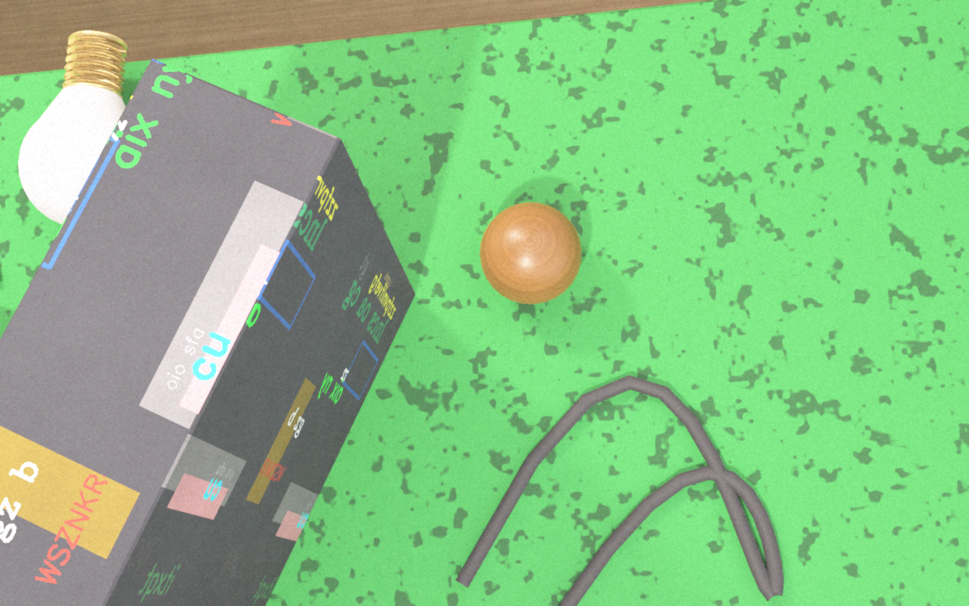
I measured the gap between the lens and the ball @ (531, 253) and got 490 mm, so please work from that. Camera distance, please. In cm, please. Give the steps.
Distance from the camera = 49.0 cm (from the question)
Answer: 49.0 cm
